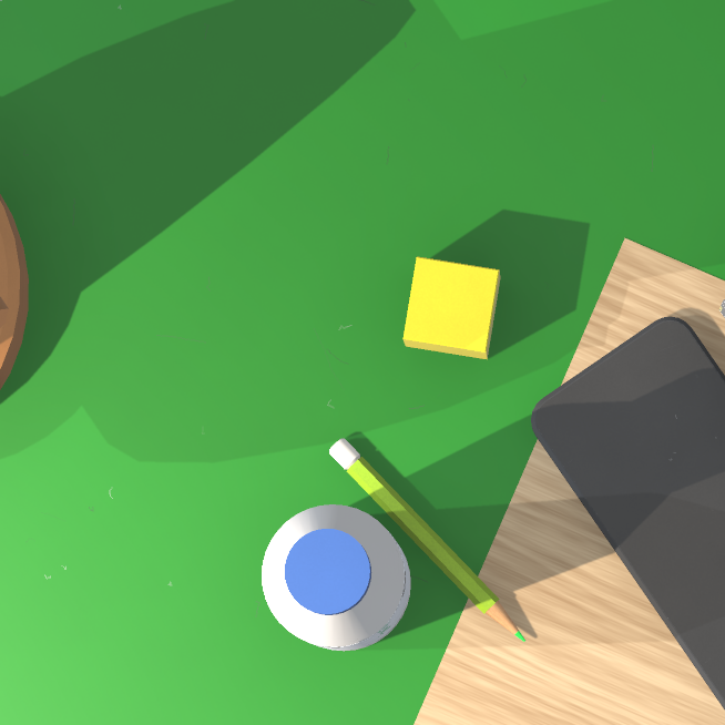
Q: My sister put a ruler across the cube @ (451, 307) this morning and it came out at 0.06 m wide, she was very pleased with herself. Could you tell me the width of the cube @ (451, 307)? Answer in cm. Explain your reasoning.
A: Physical size ≈ 6.0 cm (as stated)
There's nothing to calculate: the width is 6.0 cm.
